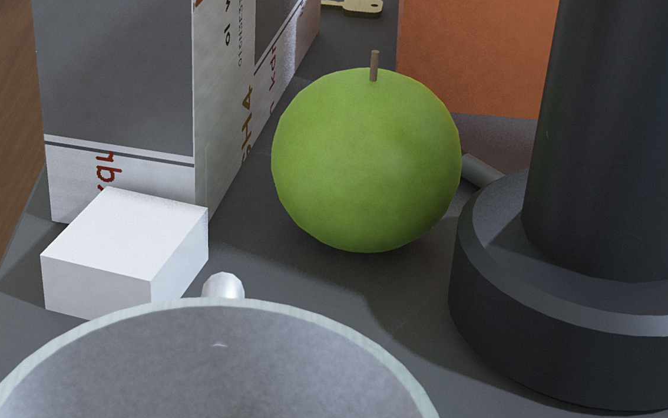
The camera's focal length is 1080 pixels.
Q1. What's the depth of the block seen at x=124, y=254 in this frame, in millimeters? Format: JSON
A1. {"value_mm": 330}

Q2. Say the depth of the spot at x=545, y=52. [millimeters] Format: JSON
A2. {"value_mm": 454}

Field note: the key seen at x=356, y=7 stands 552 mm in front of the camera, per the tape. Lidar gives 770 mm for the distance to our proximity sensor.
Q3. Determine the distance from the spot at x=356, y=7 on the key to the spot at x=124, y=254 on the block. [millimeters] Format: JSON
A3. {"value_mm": 266}

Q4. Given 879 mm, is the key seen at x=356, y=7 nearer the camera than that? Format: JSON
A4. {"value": true}

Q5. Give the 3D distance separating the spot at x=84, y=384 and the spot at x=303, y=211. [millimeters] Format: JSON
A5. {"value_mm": 143}

